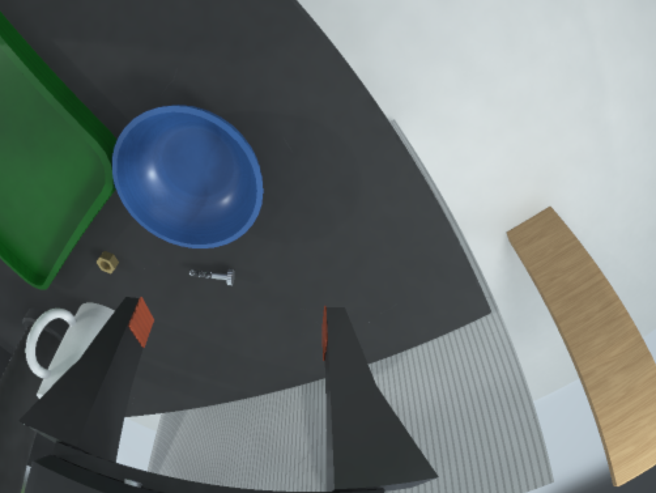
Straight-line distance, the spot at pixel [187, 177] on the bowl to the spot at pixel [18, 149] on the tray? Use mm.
147 millimetres.
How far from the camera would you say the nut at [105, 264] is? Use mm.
217 millimetres.
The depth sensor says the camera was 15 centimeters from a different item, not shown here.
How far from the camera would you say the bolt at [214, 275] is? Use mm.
220 millimetres.
